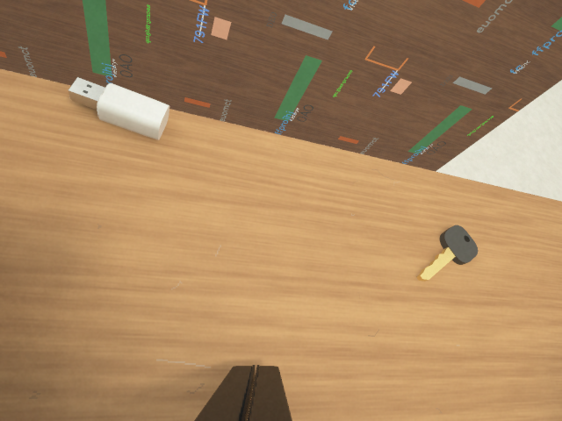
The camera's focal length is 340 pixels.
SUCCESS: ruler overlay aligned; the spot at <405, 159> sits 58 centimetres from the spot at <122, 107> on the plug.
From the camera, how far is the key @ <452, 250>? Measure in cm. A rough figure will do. That's 14 centimetres.
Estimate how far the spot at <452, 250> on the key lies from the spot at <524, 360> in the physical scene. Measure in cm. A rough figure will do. I get 5 centimetres.
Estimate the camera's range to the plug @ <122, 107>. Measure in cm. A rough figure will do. The depth is 11 centimetres.
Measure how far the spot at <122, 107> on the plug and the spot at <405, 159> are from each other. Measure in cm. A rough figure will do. Straight line: 58 centimetres.
